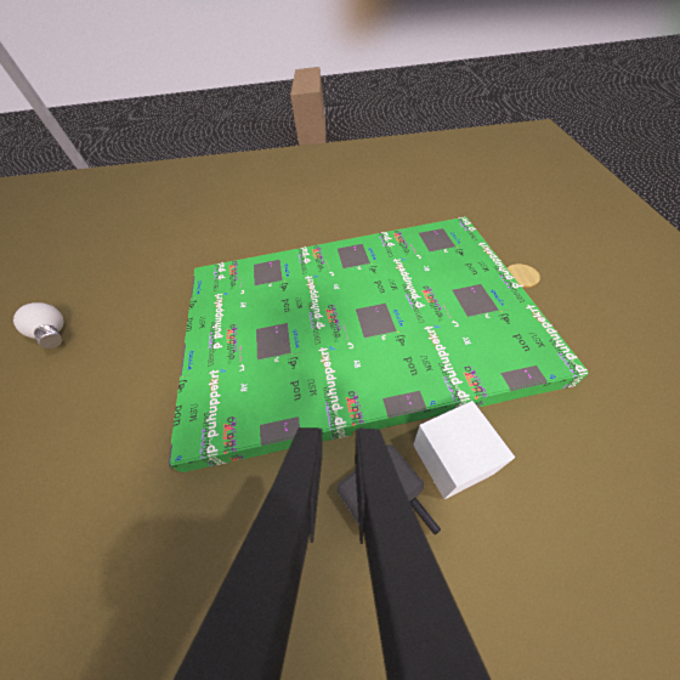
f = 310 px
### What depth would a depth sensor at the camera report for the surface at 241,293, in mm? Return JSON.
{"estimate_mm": 245}

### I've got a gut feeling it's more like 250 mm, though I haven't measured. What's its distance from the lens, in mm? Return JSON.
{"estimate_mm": 245}

